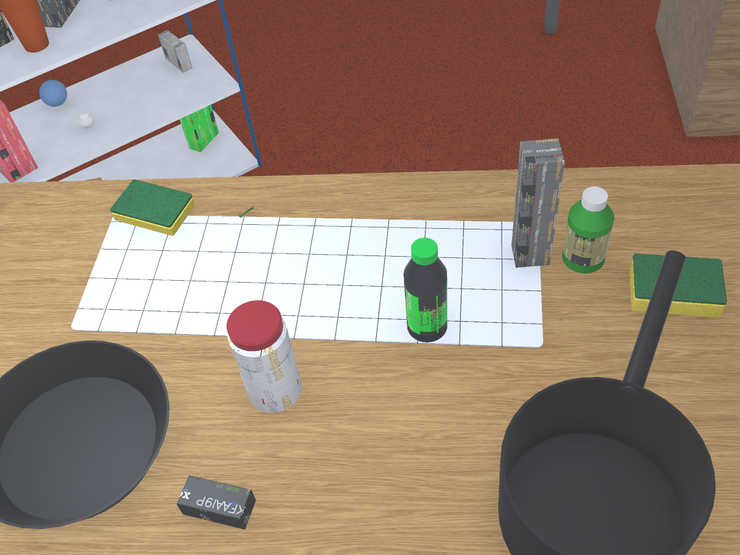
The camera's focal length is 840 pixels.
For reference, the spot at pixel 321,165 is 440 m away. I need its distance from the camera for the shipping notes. 440 m can't be right. It looks like about 2.314 m.
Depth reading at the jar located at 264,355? Maybe 0.904 m.
